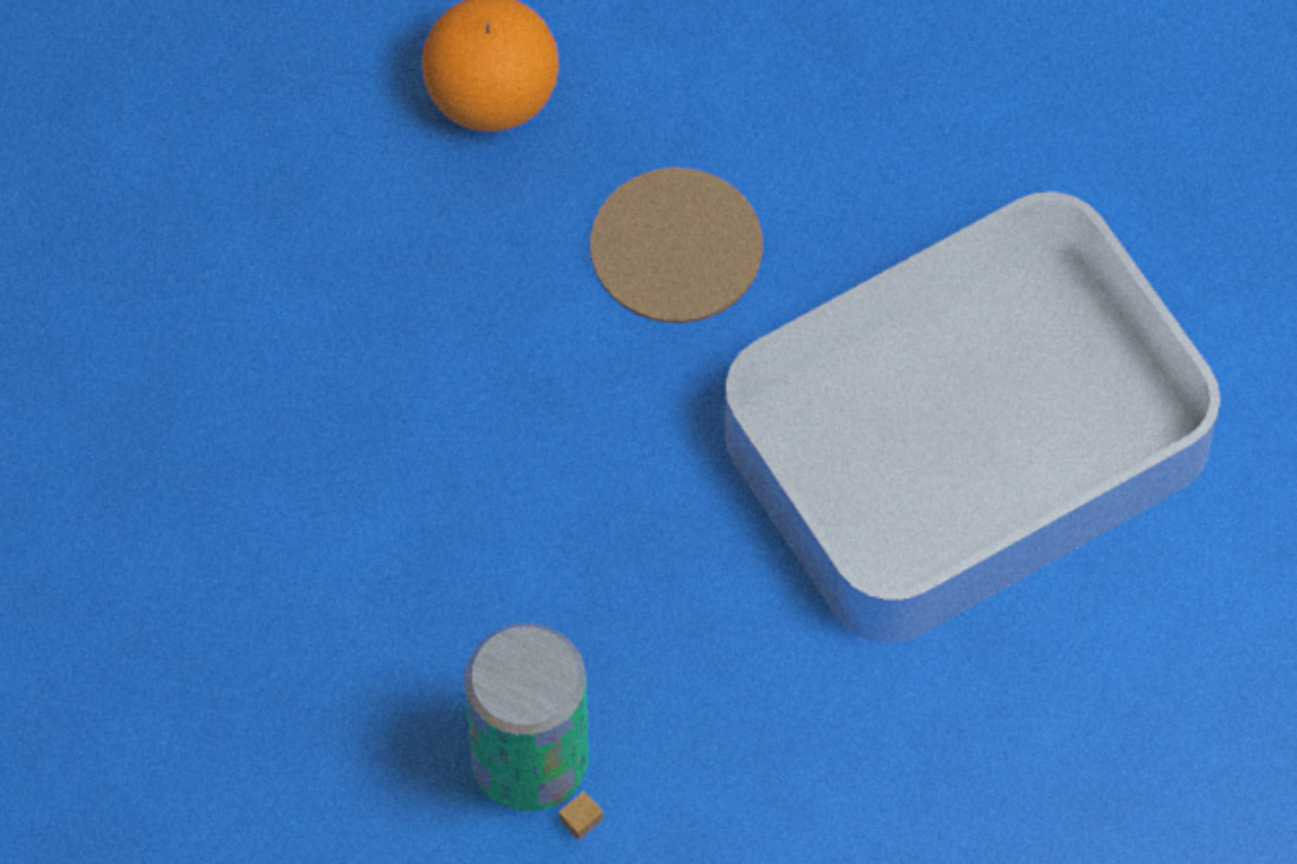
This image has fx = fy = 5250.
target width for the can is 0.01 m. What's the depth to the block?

Its depth is about 2.93 m.

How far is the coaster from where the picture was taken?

It's 3.1 m away.

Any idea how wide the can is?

Probably around 0.06 m.

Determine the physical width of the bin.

About 0.26 m.

